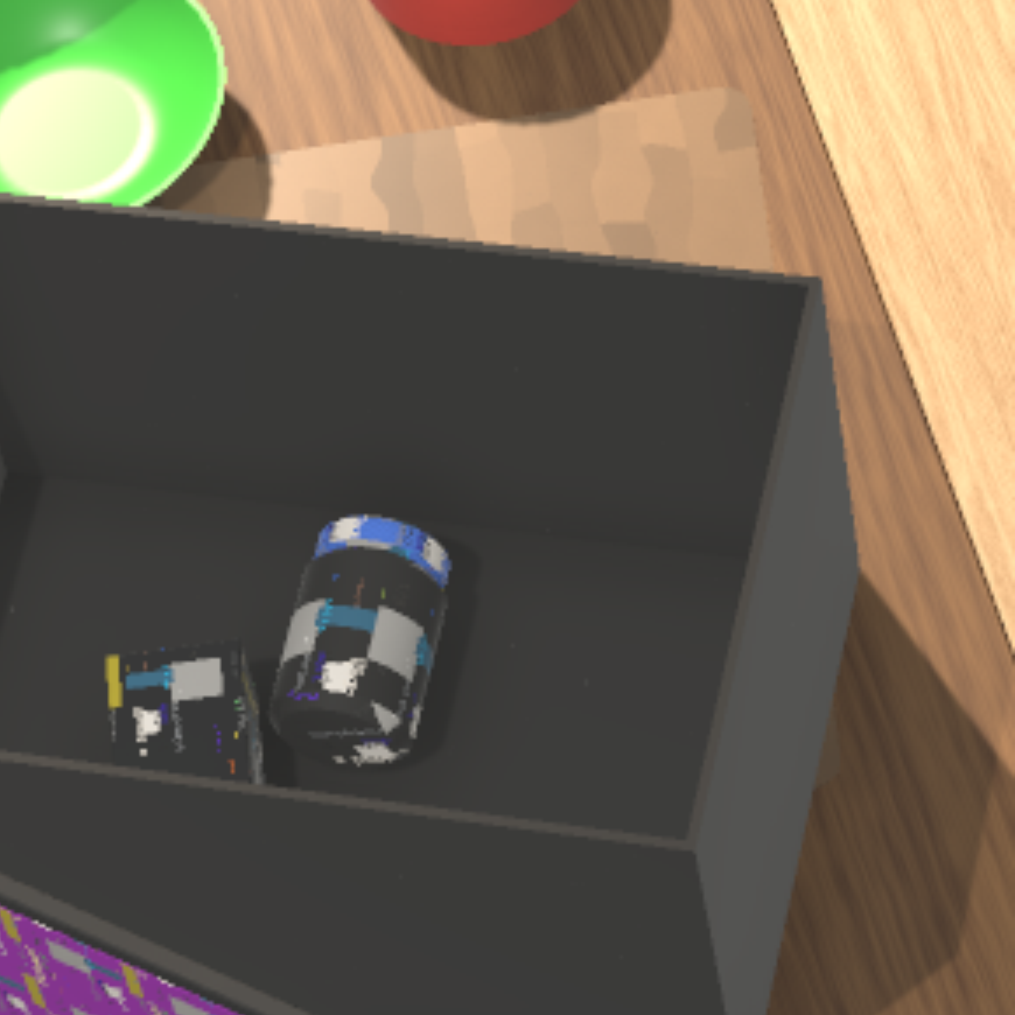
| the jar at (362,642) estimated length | 0.11 m |
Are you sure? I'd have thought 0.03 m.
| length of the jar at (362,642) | 0.11 m |
